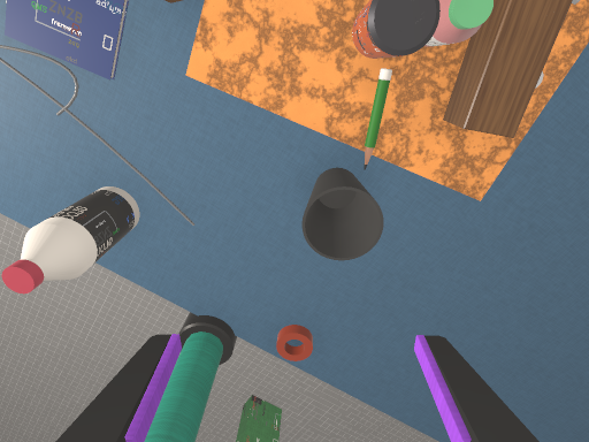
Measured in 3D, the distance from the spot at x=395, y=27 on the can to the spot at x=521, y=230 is 343 millimetres.
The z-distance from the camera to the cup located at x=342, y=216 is 443 millimetres.
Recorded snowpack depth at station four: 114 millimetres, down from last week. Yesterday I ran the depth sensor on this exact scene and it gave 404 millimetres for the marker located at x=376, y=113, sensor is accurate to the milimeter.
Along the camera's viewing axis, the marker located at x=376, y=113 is 404 millimetres out.
